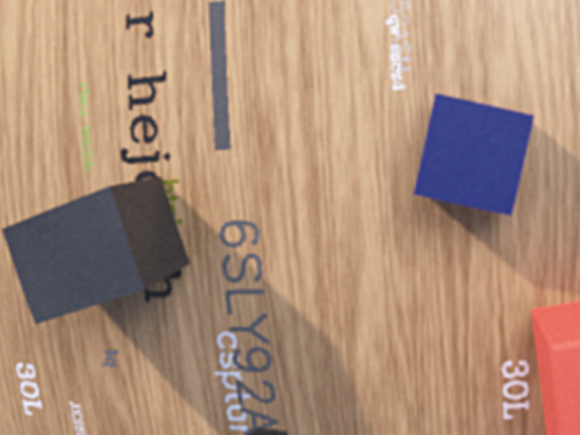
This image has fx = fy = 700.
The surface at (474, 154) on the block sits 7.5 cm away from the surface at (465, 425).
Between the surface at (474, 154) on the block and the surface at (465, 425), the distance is 7.5 cm.
